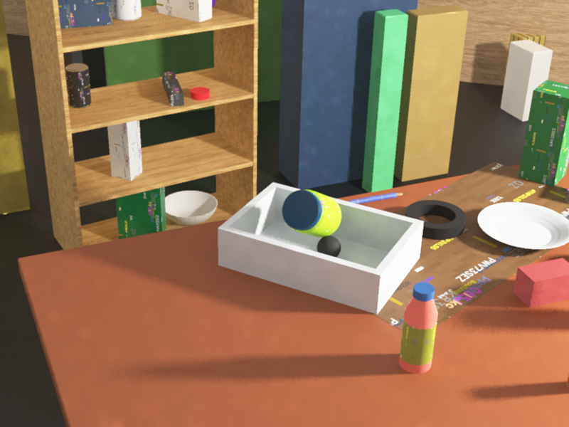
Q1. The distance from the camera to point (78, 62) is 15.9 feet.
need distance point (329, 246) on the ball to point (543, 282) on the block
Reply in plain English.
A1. I get 1.4 feet.

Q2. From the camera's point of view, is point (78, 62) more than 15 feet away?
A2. Yes.

